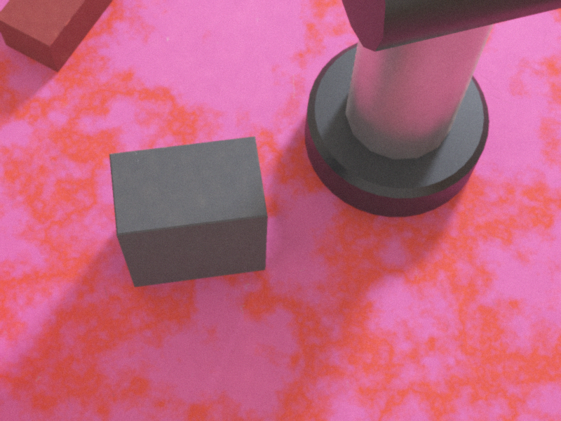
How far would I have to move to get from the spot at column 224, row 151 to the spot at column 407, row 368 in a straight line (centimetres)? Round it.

15 cm

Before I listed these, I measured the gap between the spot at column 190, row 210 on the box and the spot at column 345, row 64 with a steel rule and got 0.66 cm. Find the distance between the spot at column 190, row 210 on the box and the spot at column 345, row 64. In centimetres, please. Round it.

That 0.66 cm doesn't fit this picture. I'd estimate 14 cm.

